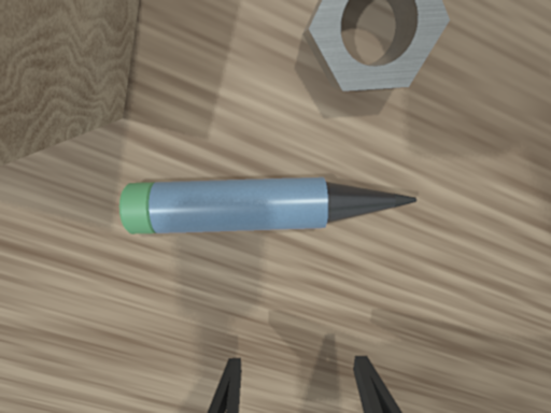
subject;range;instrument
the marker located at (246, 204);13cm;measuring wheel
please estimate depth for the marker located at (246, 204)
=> It's 13cm away.
